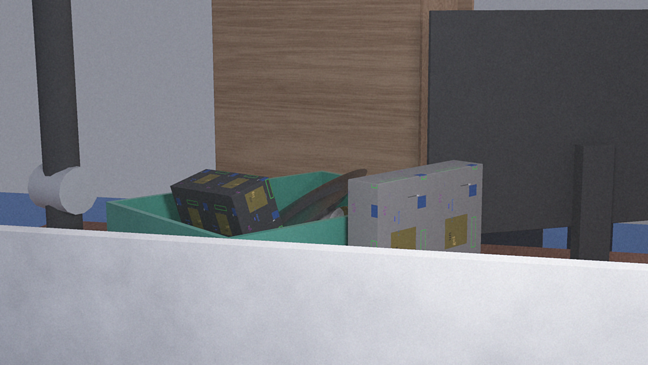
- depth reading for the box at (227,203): 48.6 inches
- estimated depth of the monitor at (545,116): 57.2 inches
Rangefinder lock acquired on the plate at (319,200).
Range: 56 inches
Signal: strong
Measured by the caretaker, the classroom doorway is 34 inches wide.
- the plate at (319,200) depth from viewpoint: 56 inches
